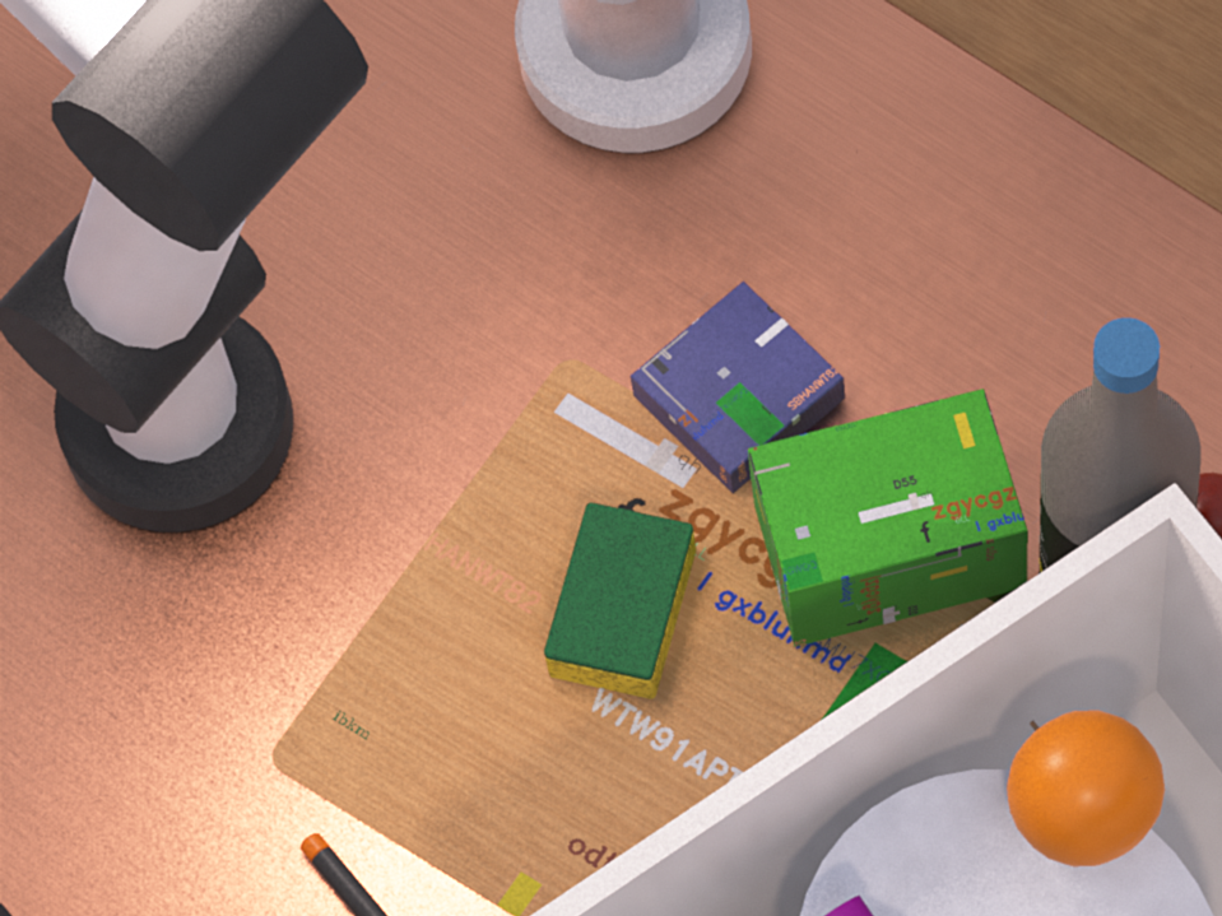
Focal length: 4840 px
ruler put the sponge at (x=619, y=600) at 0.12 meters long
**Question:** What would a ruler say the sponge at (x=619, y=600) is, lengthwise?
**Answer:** 0.12 meters

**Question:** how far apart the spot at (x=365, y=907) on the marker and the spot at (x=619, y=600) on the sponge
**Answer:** 0.26 meters

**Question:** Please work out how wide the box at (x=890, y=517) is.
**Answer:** 0.17 meters

